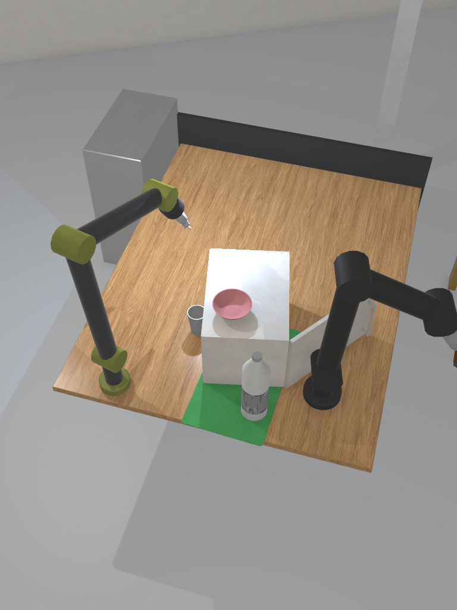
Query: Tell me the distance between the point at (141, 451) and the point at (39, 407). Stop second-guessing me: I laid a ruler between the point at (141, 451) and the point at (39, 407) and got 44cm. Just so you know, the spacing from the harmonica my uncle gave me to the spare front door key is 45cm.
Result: 44cm
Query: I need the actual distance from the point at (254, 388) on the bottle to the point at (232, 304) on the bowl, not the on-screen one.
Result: 25cm
